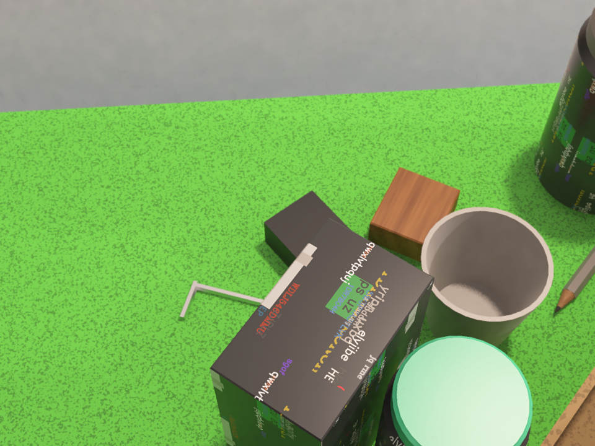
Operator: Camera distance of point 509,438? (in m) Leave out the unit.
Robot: 0.426
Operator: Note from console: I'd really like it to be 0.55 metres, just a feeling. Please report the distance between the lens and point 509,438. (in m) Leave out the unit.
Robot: 0.426
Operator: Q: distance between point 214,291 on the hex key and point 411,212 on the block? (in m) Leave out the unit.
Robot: 0.147
